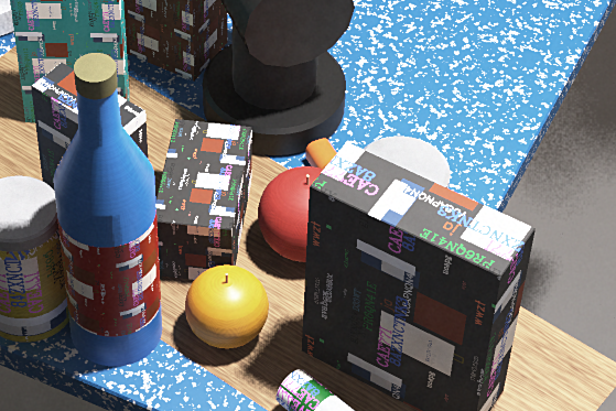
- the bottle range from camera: 131 cm
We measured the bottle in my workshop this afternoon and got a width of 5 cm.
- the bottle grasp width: 5 cm
